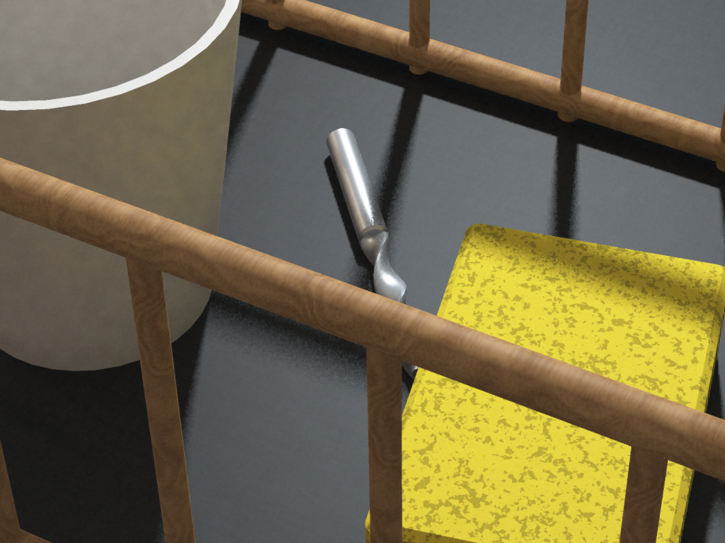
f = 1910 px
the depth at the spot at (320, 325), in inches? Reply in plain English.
It's about 12.7 inches away.

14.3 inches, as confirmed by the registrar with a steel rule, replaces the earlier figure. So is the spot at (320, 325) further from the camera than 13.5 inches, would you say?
yep

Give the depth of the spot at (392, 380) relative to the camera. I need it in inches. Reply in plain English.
14.5 inches.

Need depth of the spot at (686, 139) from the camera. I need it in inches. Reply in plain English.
Depth: 23.7 inches.

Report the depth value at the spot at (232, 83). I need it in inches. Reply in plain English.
20.2 inches from the camera.

